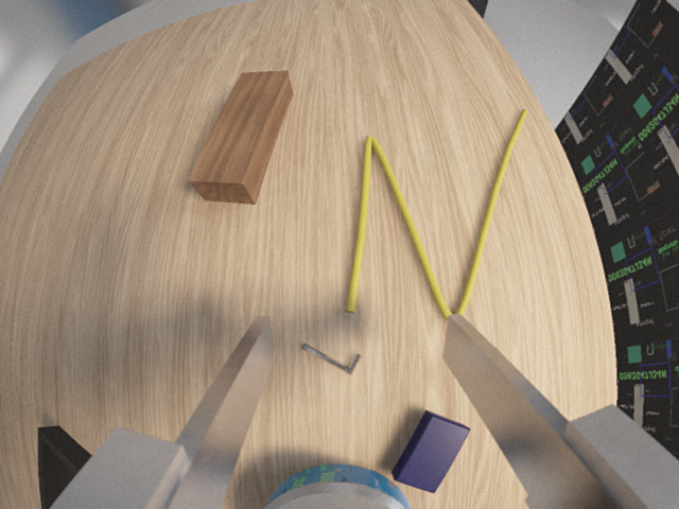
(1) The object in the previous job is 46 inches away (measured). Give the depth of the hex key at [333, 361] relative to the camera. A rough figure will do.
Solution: Looks like 6 inches.
